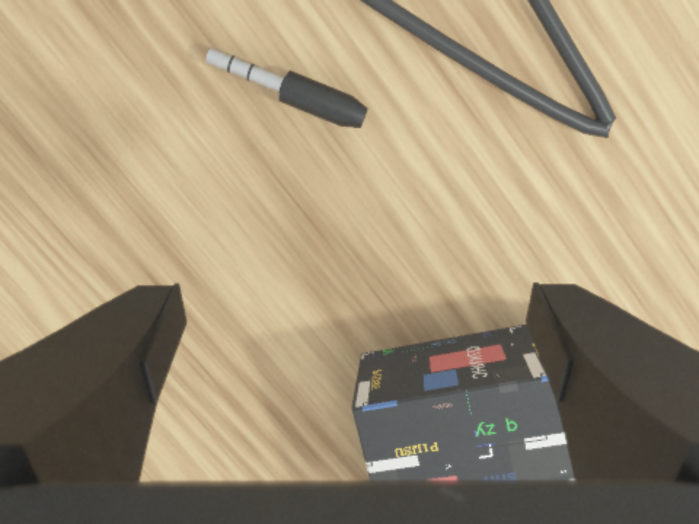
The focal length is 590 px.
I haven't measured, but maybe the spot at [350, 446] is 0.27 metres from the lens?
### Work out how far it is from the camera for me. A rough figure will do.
0.26 metres.

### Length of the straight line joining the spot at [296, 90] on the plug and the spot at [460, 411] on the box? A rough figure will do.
0.12 metres.

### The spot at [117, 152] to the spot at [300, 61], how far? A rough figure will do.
0.08 metres.

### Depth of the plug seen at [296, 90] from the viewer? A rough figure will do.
0.21 metres.

